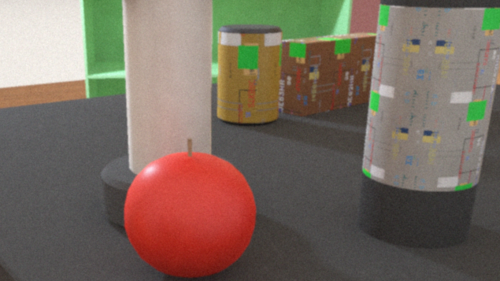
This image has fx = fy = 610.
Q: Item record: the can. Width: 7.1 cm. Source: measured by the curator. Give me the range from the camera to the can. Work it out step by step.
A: Physical size = 7.1 cm (given)
Edge pixels: (218, 74), (280, 75)
Size in the image = sqrt((280 - 218)^2 + (75 - 74)^2) = 62 px
Distance from the camera = focal length * physical size / size in the image = 610 * 7.1 / 62 = 69.9 cm
